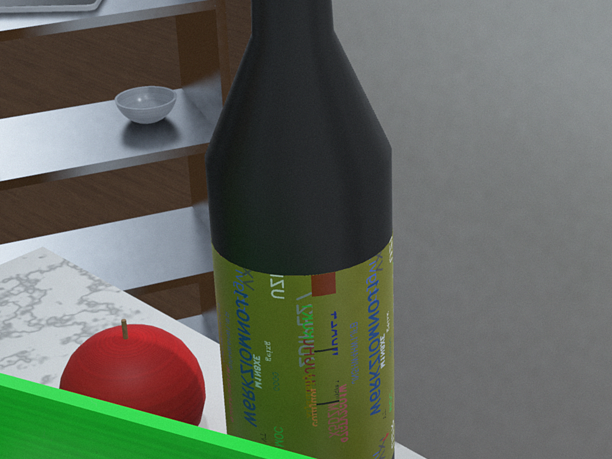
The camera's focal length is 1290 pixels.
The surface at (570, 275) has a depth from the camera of 84.7 cm.
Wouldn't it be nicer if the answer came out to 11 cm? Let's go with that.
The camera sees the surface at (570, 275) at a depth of 84.7 cm.
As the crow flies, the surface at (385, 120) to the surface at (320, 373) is 42 cm.
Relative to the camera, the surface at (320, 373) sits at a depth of 52.9 cm.
